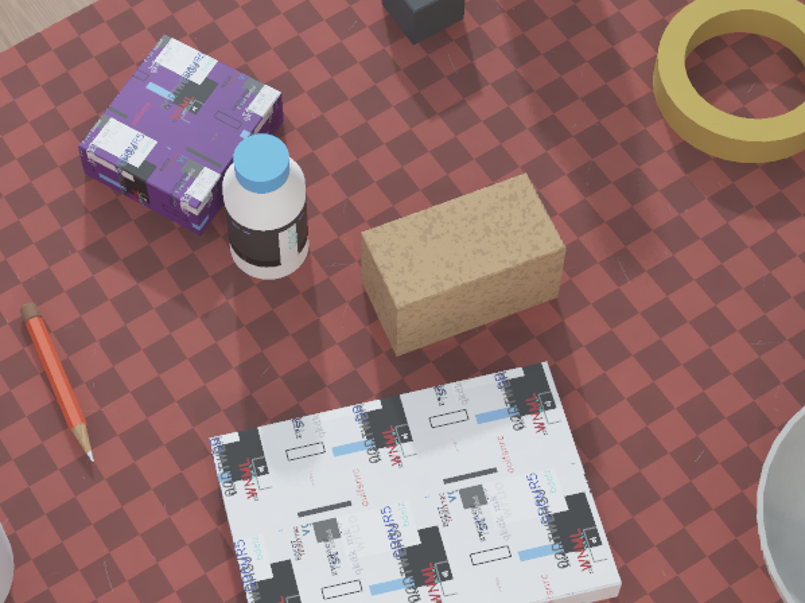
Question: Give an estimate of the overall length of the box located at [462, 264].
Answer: Roughly 0.107 m.

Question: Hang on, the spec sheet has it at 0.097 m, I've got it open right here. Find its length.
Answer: According to the information above, 0.097 m.

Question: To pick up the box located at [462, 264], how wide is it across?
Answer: 0.066 m

